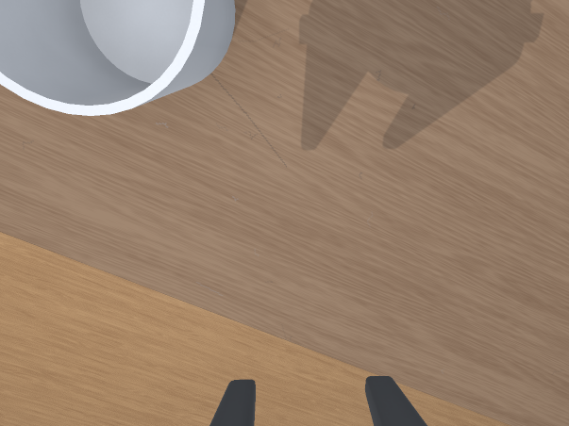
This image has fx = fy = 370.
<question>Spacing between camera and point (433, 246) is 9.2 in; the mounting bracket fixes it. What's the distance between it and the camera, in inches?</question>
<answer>9.2 in.</answer>
